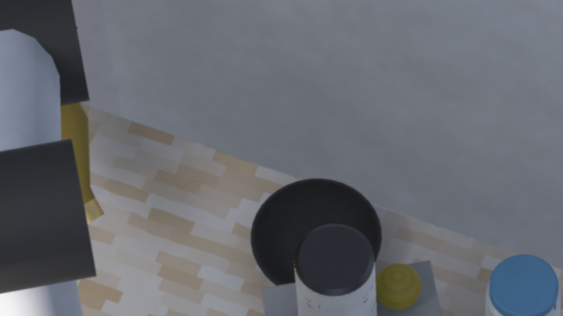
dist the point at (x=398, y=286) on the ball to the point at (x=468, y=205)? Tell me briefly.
roughly 2.2ft
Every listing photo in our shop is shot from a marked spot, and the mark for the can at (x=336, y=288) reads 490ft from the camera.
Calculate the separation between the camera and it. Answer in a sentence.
I think there's been a mix-up: it looks like 9.3ft, not 490ft.
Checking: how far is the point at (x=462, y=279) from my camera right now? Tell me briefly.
Looks like 10.1ft.
